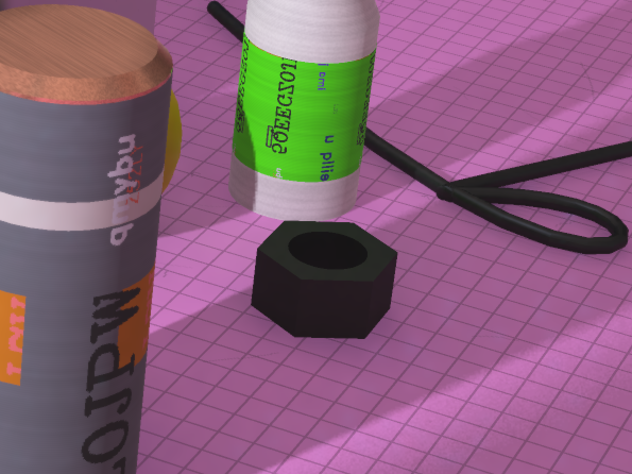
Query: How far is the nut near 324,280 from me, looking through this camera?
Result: 75.4 cm
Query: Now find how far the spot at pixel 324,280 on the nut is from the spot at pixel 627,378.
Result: 9.8 cm
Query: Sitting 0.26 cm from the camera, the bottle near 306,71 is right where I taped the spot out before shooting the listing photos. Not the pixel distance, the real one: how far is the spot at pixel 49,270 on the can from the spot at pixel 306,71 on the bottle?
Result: 21.6 cm
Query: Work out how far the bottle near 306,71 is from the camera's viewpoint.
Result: I think there's been a mix-up: it looks like 80.6 cm, not 0.26 cm.
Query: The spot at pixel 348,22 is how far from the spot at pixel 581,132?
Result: 15 cm
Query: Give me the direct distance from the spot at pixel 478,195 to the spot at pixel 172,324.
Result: 14.3 cm
